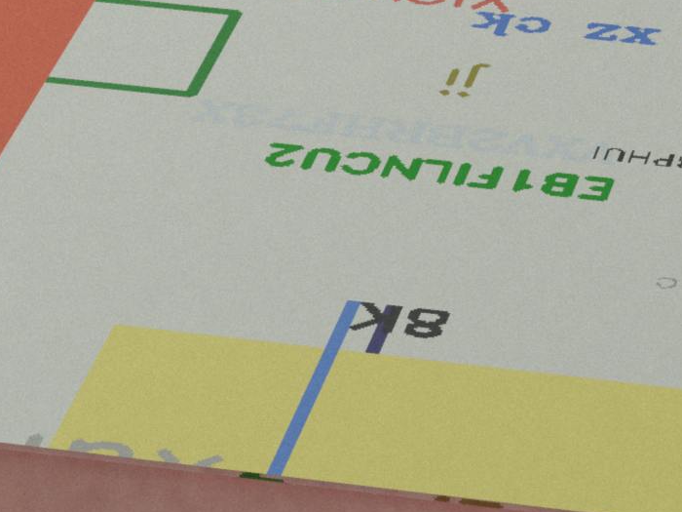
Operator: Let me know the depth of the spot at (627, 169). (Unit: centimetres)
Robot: 73.5 cm
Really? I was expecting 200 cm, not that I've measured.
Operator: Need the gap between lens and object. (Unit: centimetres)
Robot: 73.5 cm
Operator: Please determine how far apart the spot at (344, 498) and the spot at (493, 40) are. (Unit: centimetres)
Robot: 12.4 cm
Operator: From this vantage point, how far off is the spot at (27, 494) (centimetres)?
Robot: 67.7 cm
